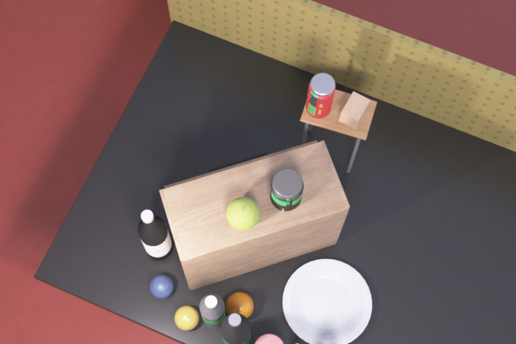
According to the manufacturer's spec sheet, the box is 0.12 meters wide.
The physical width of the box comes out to 0.12 meters.
